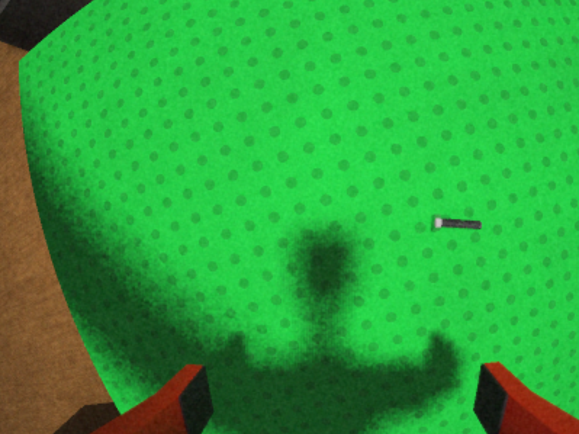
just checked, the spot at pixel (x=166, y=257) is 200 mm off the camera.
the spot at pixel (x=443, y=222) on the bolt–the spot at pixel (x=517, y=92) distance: 94 mm.
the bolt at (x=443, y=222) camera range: 168 mm.
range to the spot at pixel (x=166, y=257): 200 mm.
